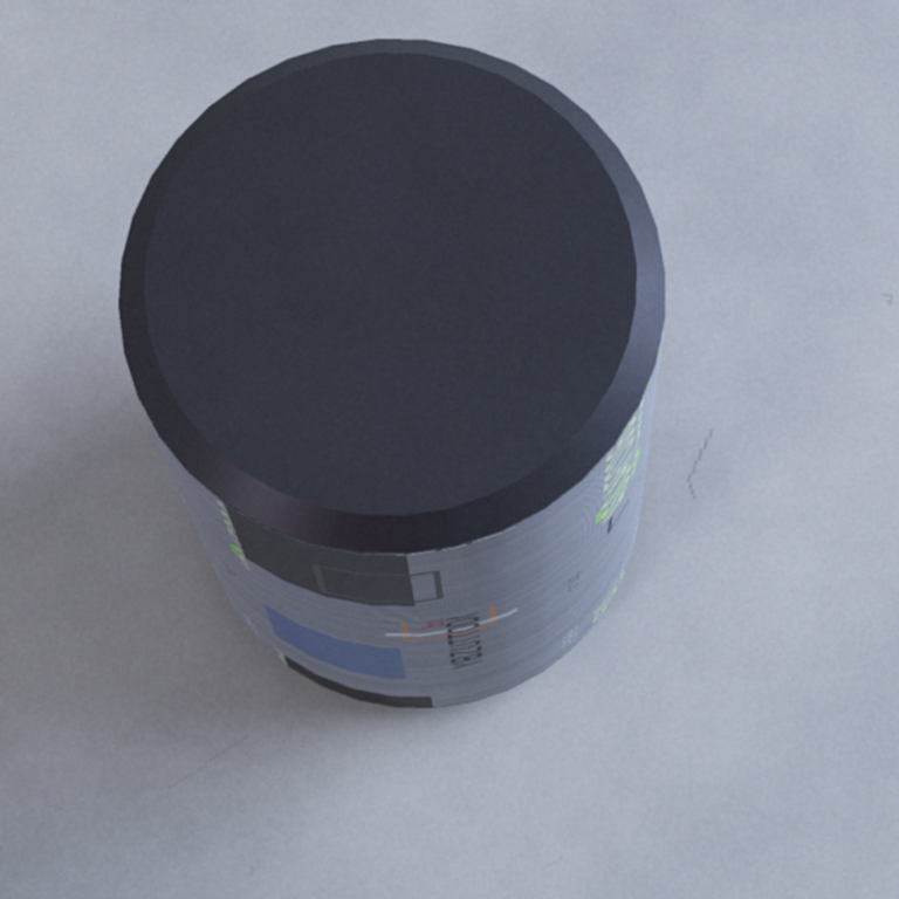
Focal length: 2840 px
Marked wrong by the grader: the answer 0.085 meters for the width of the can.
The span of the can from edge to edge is 0.073 meters.
